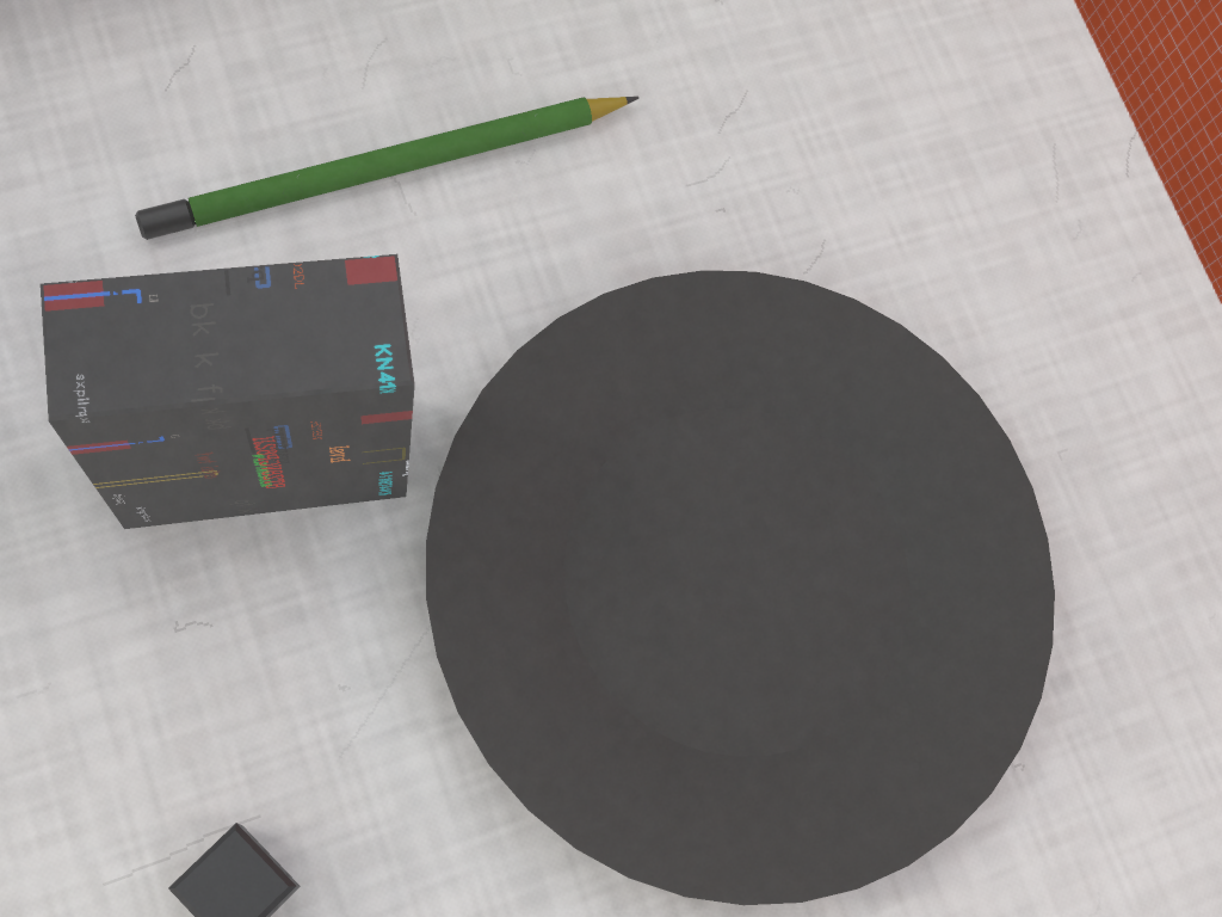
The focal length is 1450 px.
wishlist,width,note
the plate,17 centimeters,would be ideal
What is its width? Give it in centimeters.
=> Around 16.9 centimeters across.
